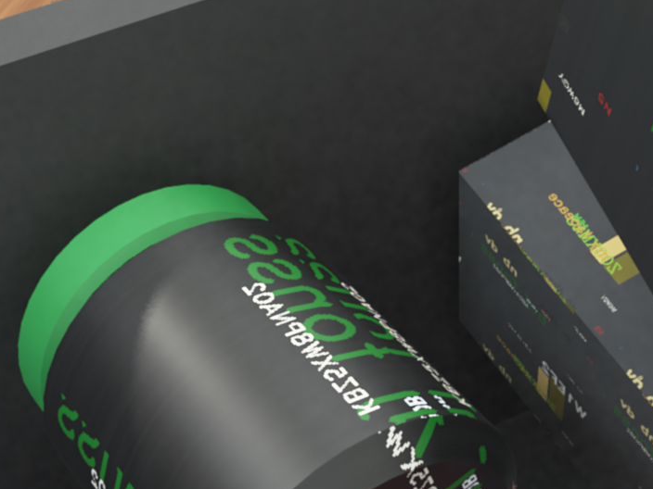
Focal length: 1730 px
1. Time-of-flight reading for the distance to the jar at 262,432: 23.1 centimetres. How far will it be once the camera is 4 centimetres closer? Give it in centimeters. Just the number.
19.1
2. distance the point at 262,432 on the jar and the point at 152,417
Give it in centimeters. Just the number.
1.9
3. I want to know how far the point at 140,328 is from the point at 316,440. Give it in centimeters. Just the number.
3.6
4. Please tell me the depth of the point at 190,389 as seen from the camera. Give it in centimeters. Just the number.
24
